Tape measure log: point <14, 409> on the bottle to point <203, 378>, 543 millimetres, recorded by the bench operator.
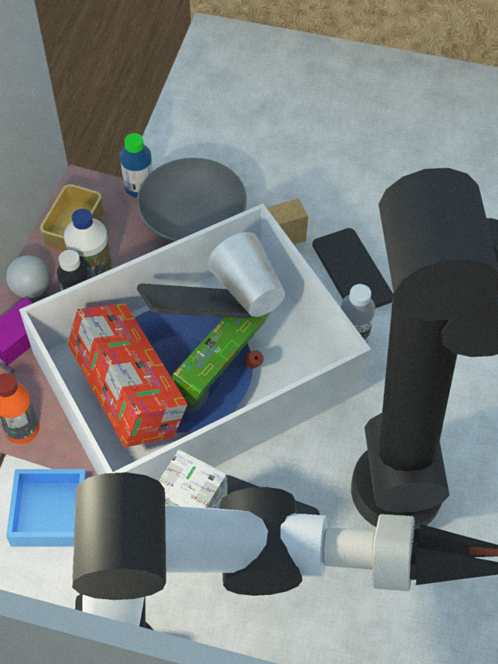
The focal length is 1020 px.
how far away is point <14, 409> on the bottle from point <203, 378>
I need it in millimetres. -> 543 millimetres.
